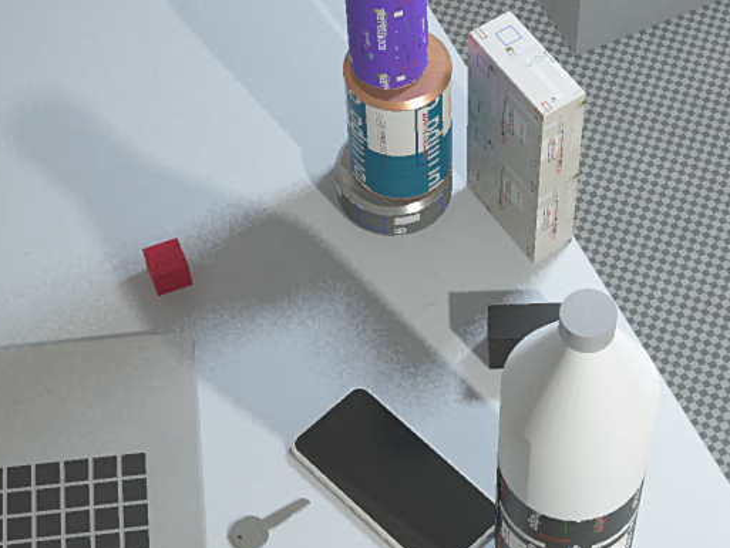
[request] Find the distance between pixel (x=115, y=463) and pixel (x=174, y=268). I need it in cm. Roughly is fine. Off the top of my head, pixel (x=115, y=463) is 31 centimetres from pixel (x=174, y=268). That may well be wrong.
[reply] It's about 15 centimetres.
